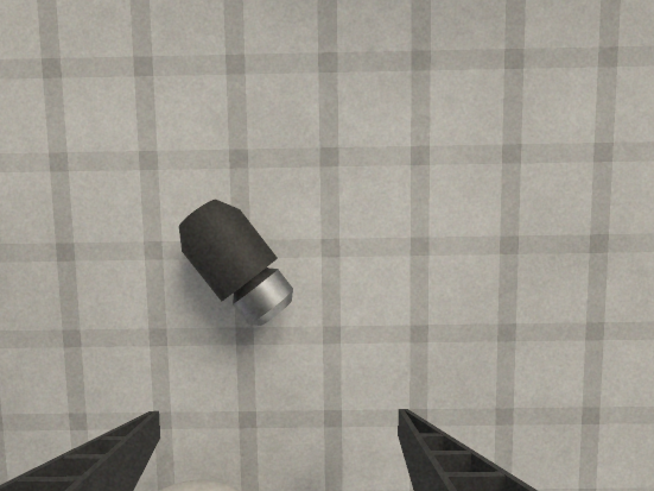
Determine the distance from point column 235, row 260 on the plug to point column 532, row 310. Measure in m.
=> Close to 0.106 meters.
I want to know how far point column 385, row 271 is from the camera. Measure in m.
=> Roughly 0.153 meters from the viewpoint.
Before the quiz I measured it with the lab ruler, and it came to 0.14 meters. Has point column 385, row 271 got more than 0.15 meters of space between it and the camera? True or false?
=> false
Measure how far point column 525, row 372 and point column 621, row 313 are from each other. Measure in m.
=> Straight line: 0.036 meters.
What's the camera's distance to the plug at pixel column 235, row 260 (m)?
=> That's 0.118 meters.
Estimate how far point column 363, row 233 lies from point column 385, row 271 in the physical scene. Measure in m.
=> I get 0.014 meters.
